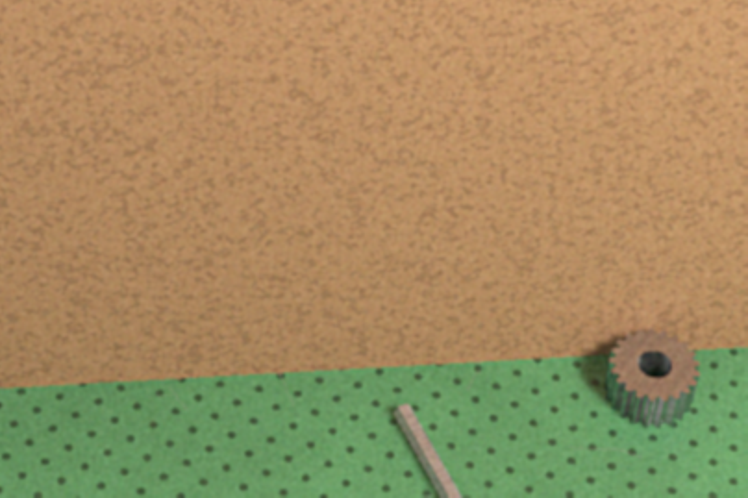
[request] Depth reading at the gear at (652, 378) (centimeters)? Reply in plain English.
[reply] 73 centimetres.
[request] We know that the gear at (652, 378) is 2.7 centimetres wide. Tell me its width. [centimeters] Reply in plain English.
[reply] The stated value is 2.7 centimetres.
